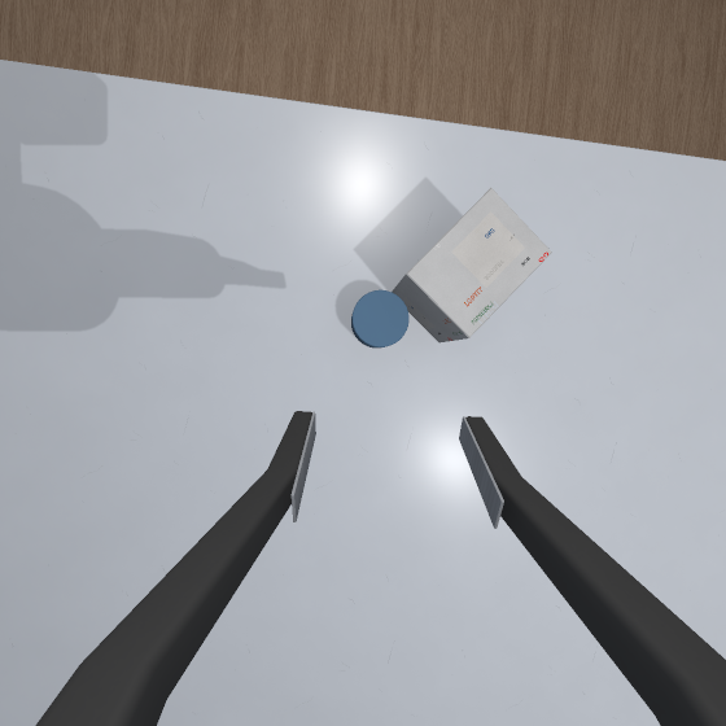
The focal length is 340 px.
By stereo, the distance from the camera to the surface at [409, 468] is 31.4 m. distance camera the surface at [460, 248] roughly 23.8 cm
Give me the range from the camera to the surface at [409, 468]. That 31.4 m doesn't fit this picture. I'd estimate 31.4 cm.
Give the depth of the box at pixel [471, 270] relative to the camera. roughly 23.8 cm
